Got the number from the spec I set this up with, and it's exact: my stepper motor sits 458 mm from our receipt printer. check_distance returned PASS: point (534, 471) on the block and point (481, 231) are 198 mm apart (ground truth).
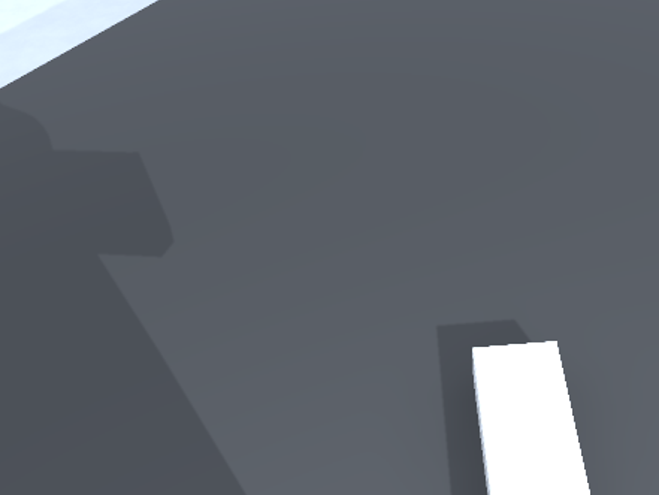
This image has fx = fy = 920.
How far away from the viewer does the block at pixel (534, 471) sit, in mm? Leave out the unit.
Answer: 399
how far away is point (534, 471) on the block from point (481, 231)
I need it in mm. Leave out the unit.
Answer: 198
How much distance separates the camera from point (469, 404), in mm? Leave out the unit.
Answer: 463
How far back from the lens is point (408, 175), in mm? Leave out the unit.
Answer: 618
